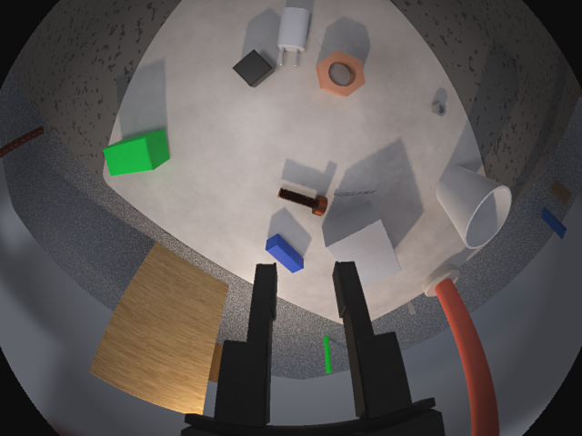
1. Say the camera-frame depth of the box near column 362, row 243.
I'd estimate 21.5 centimeters.
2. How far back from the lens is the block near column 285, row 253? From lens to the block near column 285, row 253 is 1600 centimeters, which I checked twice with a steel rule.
It looks closer to 24.9 centimeters, so I'd double-check that 1600 centimeters.
